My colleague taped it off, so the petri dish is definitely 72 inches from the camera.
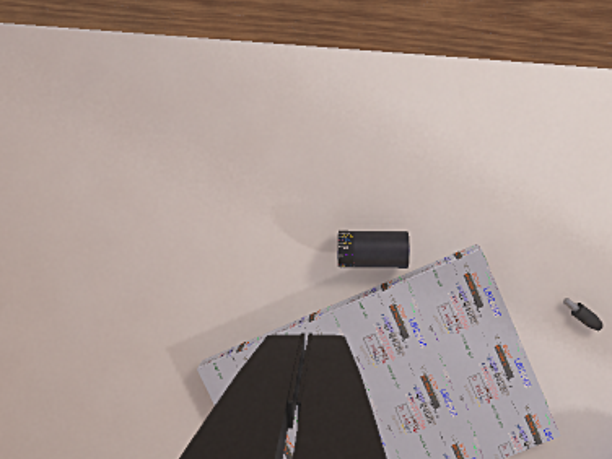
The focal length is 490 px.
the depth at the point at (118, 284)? approximately 15.5 inches
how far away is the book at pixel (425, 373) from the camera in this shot approximately 14.5 inches
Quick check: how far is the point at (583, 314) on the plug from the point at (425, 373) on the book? approximately 4.8 inches
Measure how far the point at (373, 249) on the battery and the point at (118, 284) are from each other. approximately 7.7 inches
